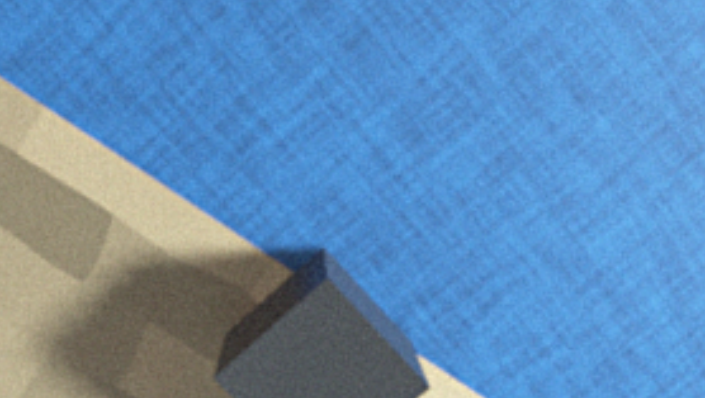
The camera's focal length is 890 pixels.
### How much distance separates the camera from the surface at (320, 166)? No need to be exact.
11 inches

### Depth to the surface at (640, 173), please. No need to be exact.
11 inches

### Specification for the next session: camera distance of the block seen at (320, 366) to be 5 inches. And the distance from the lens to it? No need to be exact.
9 inches

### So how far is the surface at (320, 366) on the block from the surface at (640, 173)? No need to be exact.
5 inches

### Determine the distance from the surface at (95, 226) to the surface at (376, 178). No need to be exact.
3 inches

